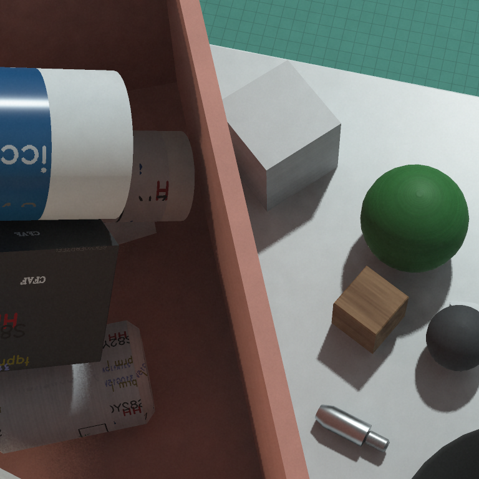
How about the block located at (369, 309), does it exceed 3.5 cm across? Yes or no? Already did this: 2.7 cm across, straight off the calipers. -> no
